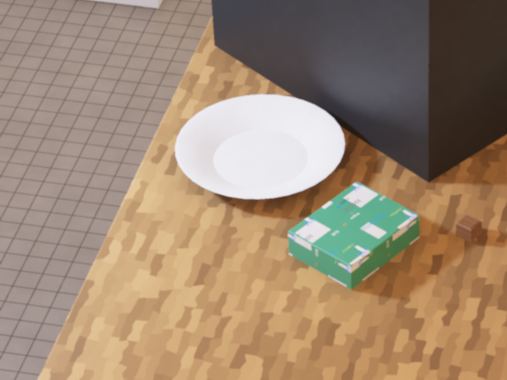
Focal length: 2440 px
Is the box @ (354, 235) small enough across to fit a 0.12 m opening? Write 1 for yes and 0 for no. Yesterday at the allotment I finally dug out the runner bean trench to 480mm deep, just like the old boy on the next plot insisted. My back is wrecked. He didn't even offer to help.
1
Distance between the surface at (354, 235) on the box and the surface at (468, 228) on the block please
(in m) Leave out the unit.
0.1
